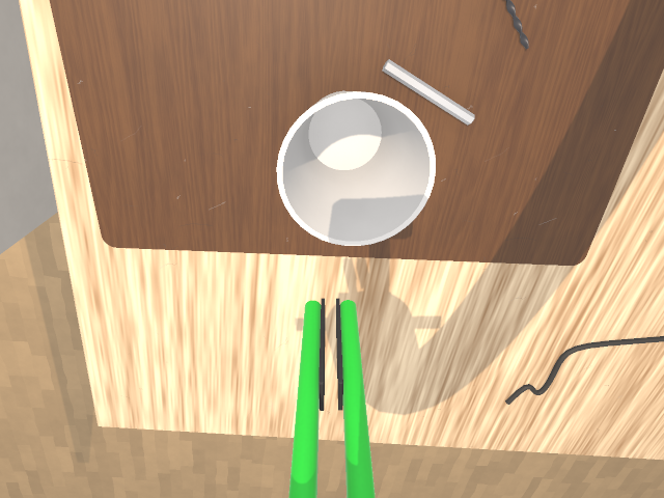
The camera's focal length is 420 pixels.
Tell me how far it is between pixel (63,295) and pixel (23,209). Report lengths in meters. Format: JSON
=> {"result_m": 0.637}
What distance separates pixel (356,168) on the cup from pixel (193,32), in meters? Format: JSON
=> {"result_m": 0.139}
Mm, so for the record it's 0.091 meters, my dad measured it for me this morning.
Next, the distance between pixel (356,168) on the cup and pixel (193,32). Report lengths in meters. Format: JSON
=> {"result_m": 0.091}
